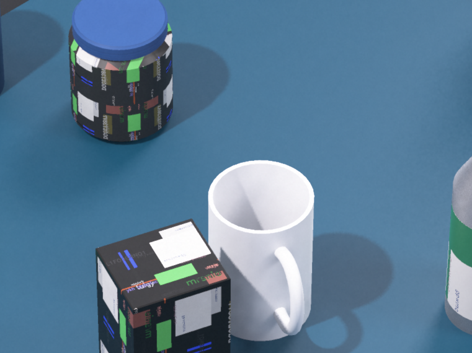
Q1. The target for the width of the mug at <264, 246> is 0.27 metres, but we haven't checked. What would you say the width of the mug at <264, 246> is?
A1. My estimate is 0.07 metres.

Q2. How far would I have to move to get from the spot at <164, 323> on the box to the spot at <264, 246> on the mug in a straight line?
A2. Around 0.11 metres, point to point.

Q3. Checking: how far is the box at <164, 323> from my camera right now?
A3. Around 2.32 metres.

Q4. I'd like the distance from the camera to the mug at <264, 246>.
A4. Roughly 2.37 metres from the viewpoint.

